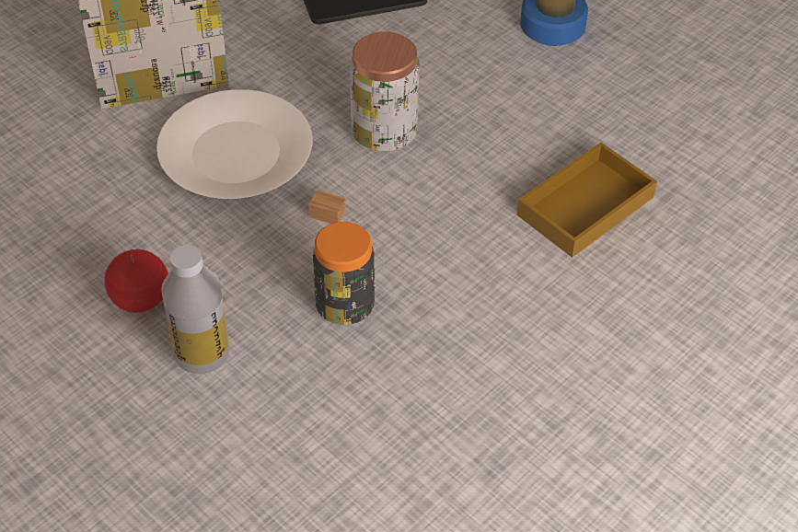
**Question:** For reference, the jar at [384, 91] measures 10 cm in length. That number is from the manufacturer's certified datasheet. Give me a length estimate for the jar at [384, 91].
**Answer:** 10 cm

